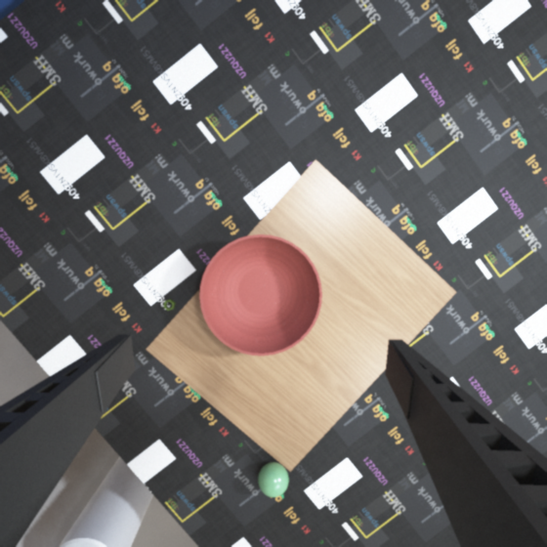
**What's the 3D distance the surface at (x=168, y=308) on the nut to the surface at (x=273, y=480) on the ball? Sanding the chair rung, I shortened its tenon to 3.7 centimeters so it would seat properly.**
Approximately 25.6 centimeters

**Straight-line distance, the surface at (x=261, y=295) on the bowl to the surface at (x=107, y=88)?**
Approximately 32.4 centimeters

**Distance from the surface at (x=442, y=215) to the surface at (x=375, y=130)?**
Approximately 14.3 centimeters

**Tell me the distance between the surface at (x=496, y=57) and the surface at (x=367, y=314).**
Approximately 37.1 centimeters

